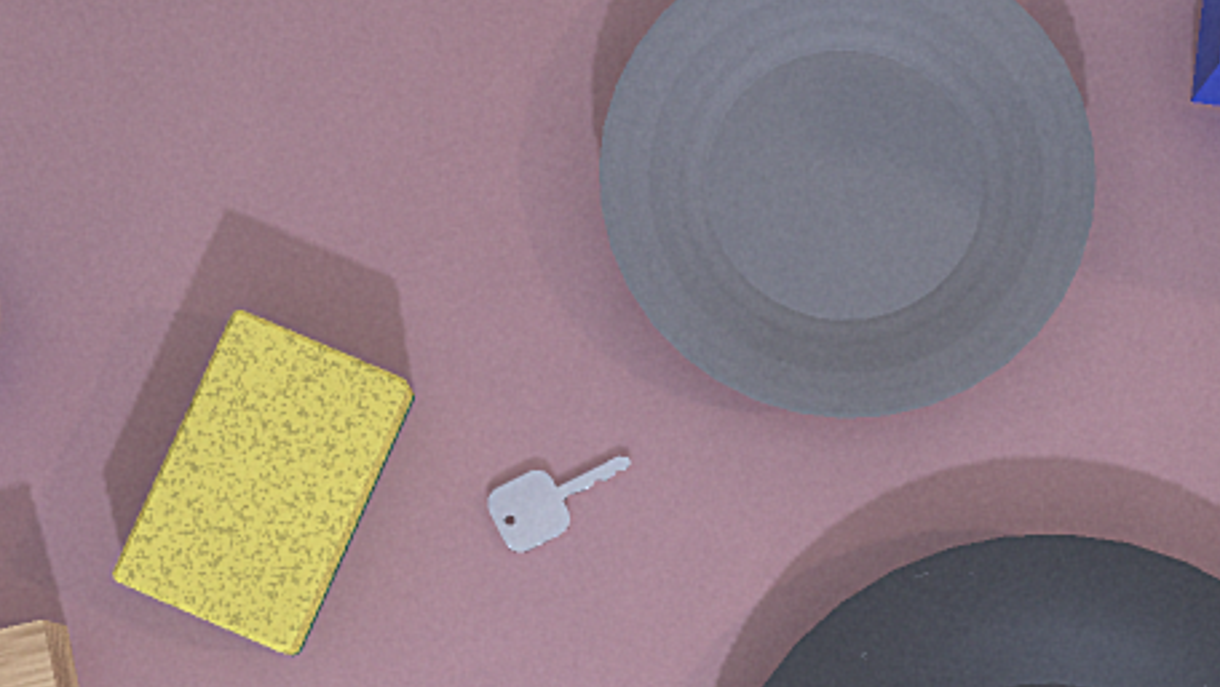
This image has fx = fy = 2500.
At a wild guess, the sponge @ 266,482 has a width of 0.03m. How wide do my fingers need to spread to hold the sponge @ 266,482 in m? 0.07
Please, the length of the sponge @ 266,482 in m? 0.11
